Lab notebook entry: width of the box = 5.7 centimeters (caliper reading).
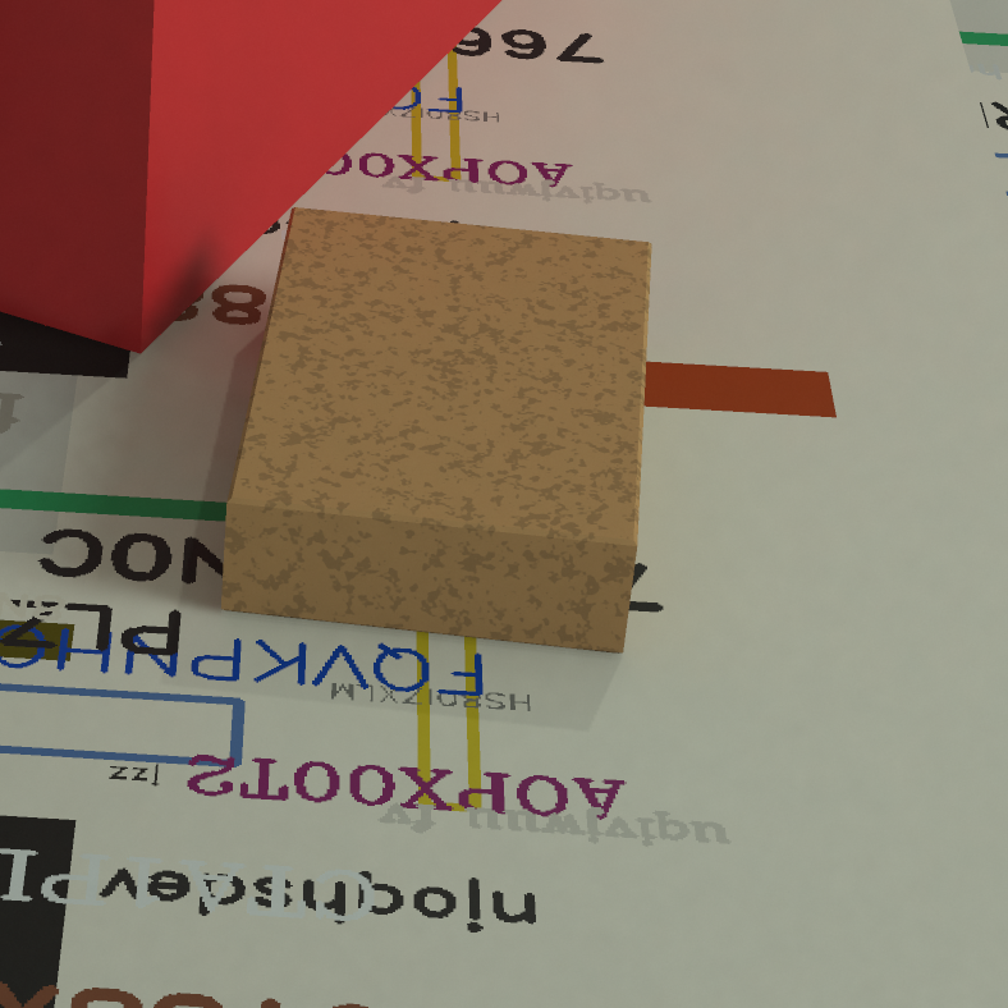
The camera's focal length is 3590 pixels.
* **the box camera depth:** 51.8 centimeters
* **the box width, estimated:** 5.7 centimeters
